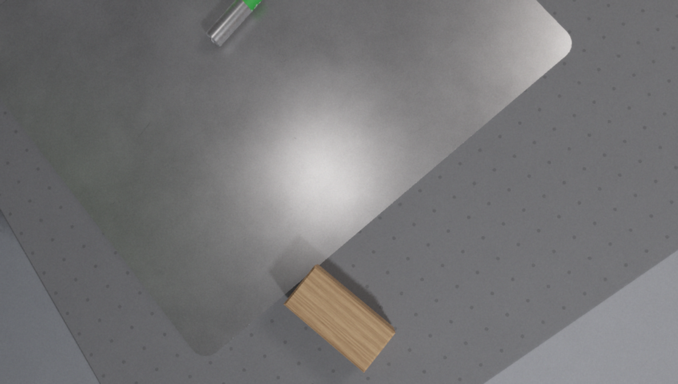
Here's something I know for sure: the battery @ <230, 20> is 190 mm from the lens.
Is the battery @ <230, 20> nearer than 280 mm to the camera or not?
Yes.
